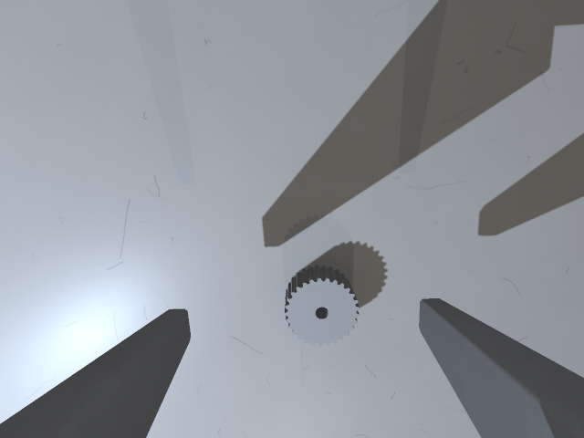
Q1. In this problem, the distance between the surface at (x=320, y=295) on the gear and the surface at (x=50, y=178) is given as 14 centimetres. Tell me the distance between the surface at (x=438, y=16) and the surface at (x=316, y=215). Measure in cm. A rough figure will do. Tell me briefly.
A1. 10 centimetres

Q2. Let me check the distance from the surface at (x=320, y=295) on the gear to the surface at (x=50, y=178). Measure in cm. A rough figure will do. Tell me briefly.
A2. You said it's 14 centimetres.

